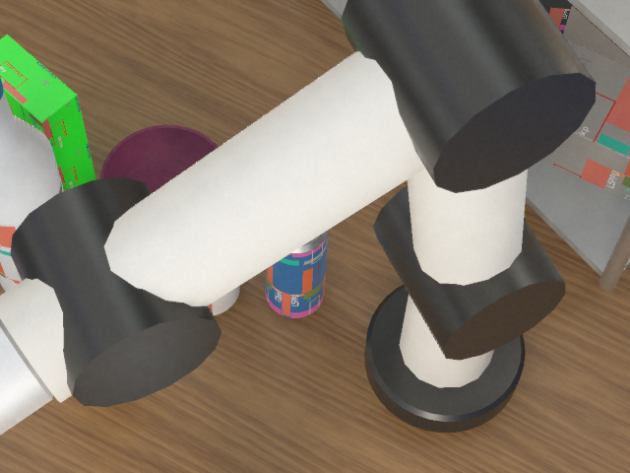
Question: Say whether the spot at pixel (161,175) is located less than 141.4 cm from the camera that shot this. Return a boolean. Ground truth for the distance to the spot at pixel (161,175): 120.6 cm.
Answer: True.

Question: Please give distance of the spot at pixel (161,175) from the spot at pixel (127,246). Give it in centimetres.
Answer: Straight line: 39.9 cm.

